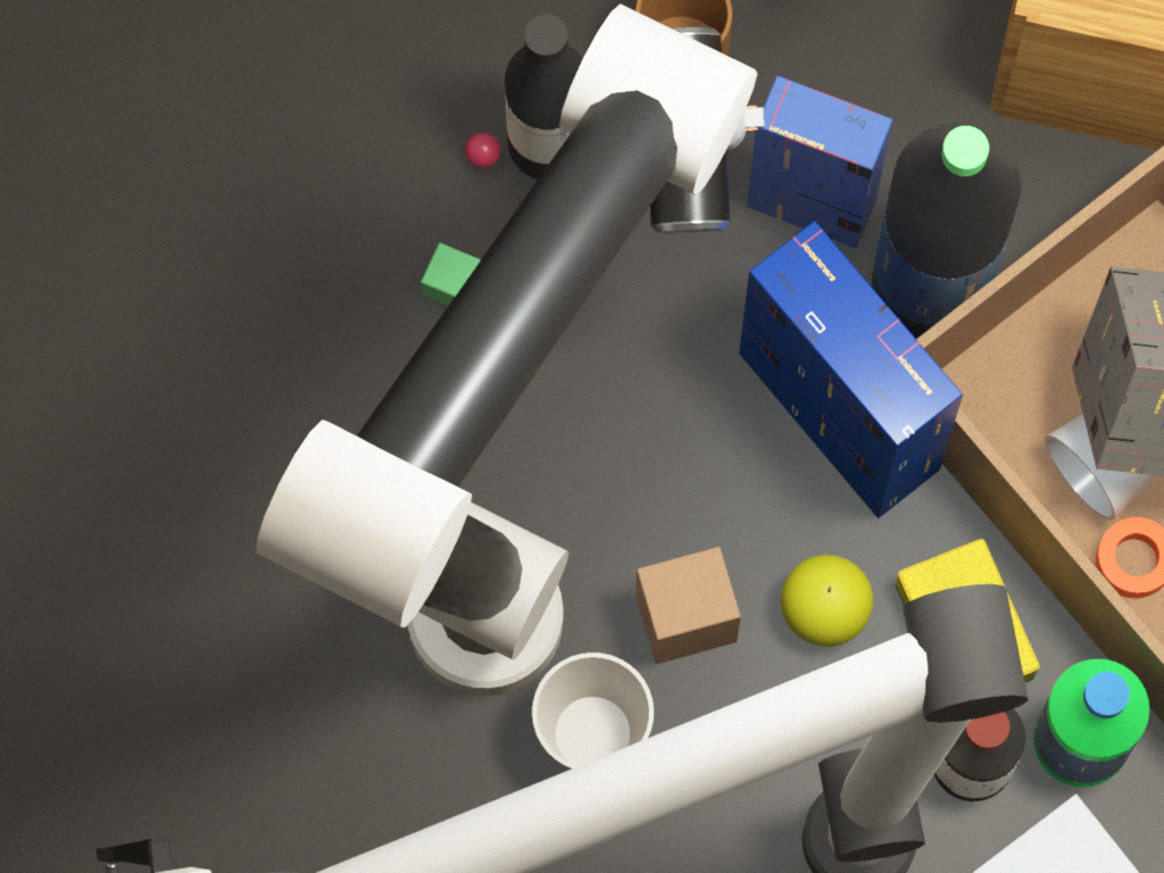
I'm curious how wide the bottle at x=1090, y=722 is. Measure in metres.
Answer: Probably around 0.07 metres.
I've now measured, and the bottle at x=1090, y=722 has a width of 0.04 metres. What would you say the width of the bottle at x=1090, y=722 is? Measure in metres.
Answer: 0.04 metres
